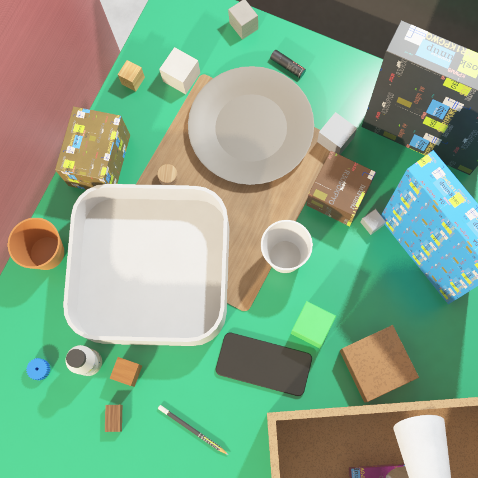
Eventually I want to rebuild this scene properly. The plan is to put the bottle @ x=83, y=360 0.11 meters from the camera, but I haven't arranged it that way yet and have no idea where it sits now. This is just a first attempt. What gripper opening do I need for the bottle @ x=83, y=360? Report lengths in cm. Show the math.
Depth: about 123.2 cm
Opposite edges: (79, 374), (88, 347)
Size in pixels = sqrt((88 - 79)^2 + (374 - 347)^2) = 28 px
Focal length: about 750 px
Real size = depth * size in pixels / focal length = 123.2 * 28 / 750 = 4.6 cm
